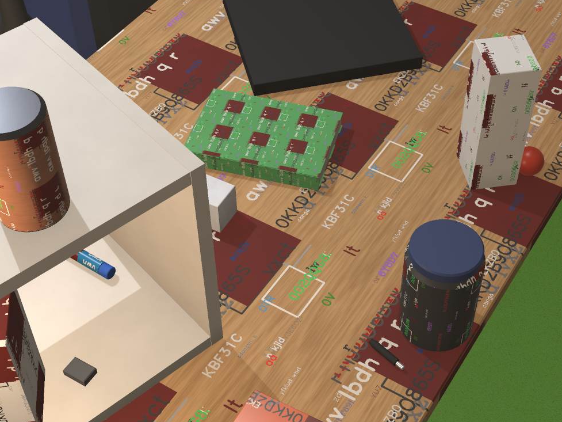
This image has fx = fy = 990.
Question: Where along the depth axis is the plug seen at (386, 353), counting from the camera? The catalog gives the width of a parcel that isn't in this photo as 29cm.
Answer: 114.3cm

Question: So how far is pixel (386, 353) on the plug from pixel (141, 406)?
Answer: 28.3cm

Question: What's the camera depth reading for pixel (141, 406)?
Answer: 111.4cm

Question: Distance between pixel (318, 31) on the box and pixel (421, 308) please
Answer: 58.2cm

